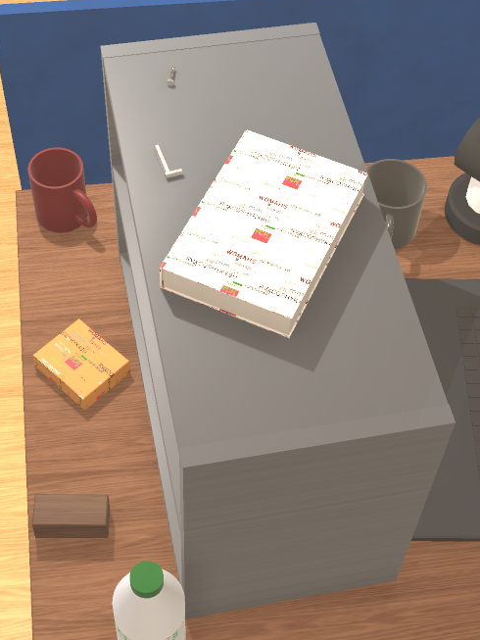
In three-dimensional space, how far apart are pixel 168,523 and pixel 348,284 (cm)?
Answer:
37.5cm.
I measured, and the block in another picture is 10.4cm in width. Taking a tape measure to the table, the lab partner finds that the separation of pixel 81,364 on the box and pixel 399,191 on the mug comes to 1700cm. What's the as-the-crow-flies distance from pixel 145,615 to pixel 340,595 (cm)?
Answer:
26.4cm.
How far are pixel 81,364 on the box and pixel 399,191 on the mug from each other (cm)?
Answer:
I think there's been a mix-up: it looks like 47.8cm, not 1700cm.
